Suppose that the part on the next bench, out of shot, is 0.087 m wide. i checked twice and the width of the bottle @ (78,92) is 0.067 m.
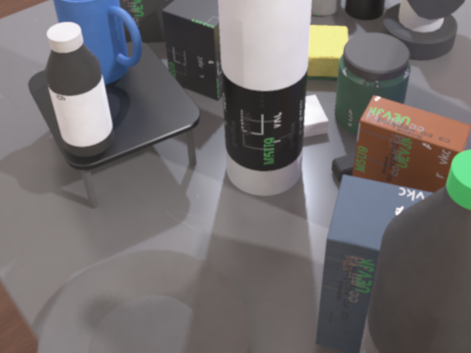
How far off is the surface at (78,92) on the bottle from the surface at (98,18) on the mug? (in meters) Around 0.156 m.
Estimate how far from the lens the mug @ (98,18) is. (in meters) Around 0.958 m.
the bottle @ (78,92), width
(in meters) 0.067 m.
